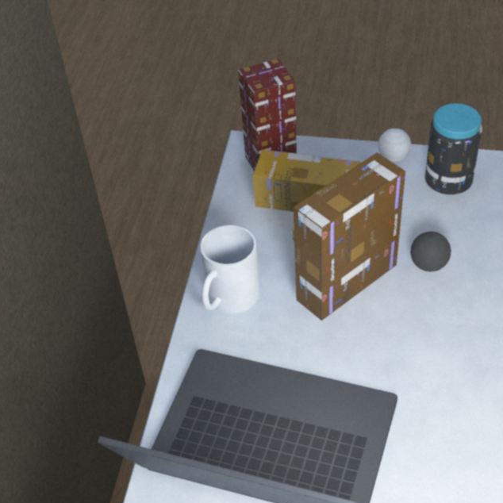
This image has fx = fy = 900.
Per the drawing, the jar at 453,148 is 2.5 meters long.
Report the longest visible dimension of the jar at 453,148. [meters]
It looks closer to 0.16 meters, so I'd double-check that 2.5 meters.

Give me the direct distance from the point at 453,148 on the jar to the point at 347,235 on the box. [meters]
0.31 meters

